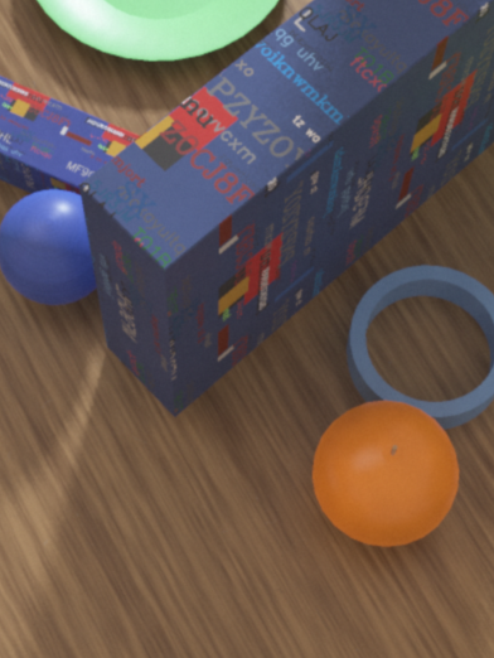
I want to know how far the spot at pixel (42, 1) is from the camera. roughly 95 centimetres
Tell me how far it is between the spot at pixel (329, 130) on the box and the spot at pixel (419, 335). roughly 22 centimetres
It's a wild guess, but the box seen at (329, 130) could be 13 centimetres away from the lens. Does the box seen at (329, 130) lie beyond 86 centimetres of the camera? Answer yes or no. no
